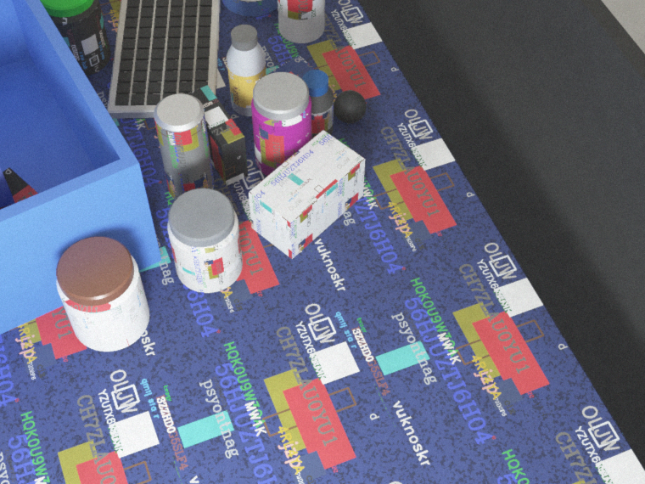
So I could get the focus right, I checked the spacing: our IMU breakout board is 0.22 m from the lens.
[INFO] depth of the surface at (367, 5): 1.71 m
